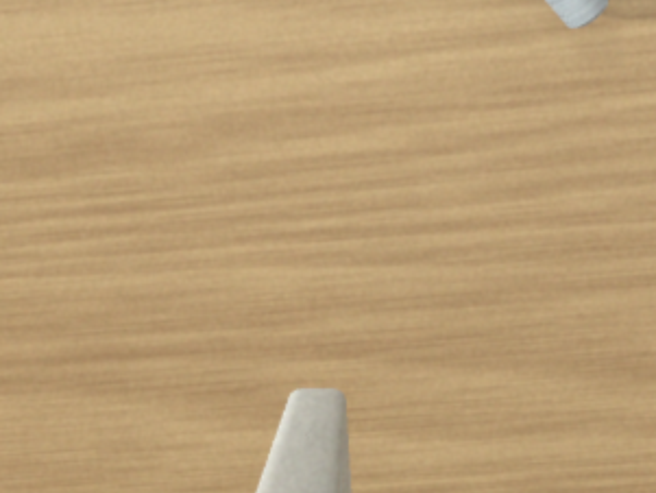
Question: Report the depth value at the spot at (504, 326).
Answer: ~274 millimeters.

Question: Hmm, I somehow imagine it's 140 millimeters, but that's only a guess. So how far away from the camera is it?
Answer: ~274 millimeters.

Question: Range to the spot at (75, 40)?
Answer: ~246 millimeters.

